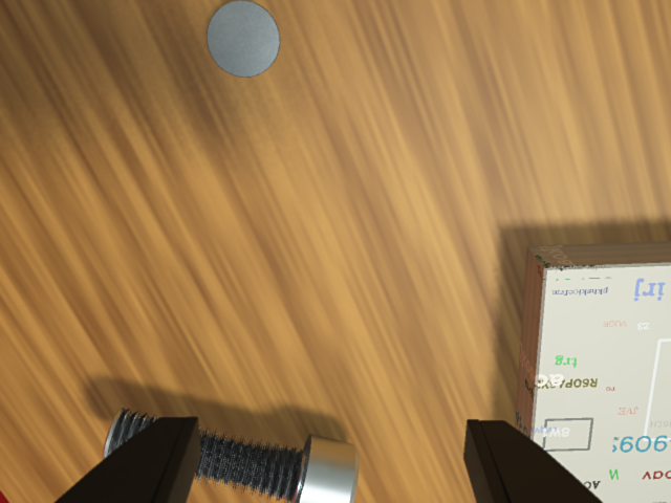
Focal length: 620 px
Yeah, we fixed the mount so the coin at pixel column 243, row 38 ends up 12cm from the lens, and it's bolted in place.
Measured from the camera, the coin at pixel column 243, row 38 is 12cm away.
